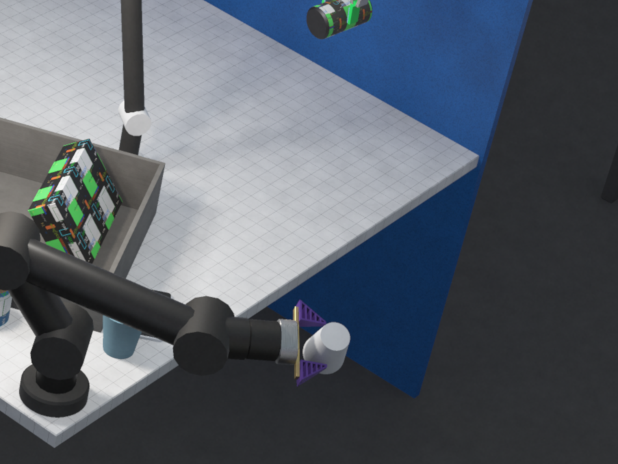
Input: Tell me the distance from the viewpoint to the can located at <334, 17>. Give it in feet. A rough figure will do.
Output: 14
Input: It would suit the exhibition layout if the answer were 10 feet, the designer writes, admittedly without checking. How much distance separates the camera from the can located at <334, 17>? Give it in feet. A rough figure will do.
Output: 14
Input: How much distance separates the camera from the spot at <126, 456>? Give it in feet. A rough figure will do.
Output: 16
